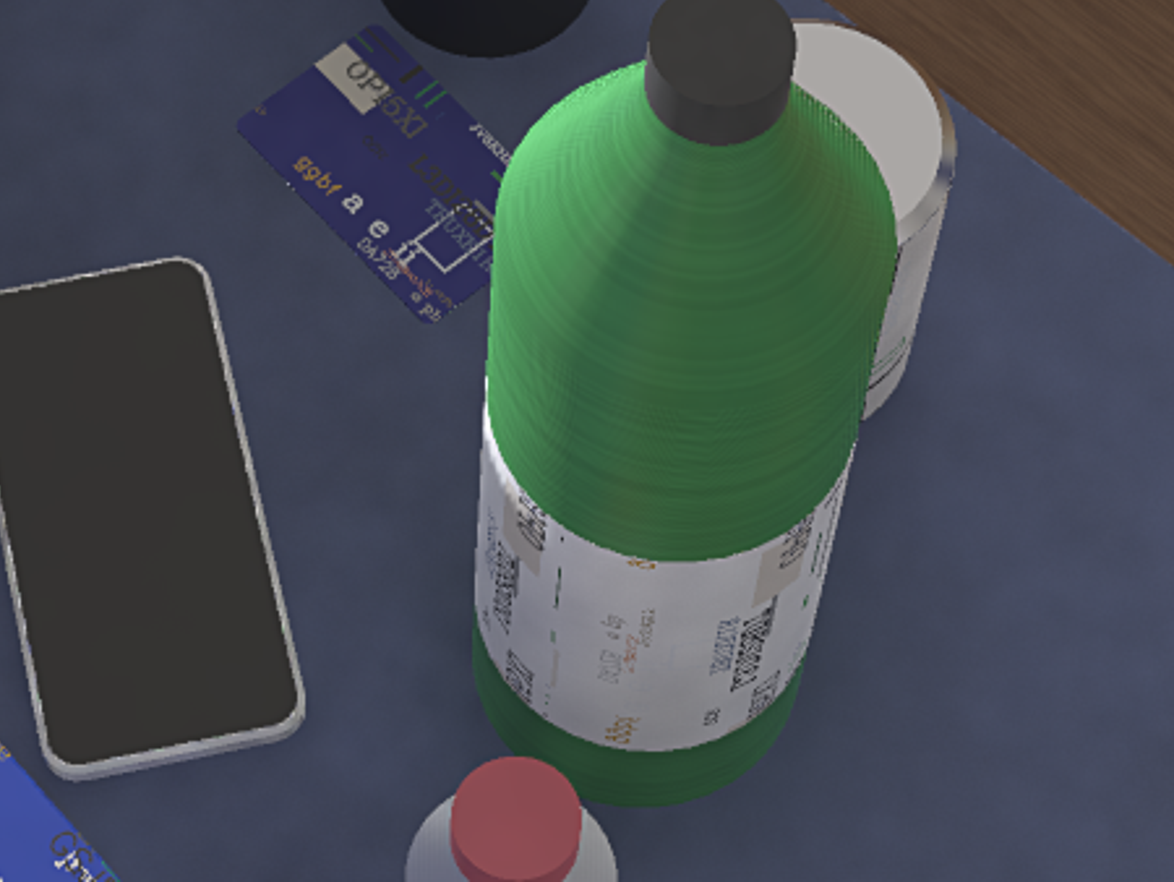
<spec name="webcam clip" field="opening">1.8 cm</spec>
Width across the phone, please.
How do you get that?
Depth ≈ 111.9 cm
Endpoints: (3, 543), (256, 492)
Span in pixels = √((256 − 3)² + (543 − 492)²) = 258 px
Focal length ≈ 4150 px
Physical span = depth × span in pixels ÷ focal length = 111.9 × 258 ÷ 4150 = 7.0 cm
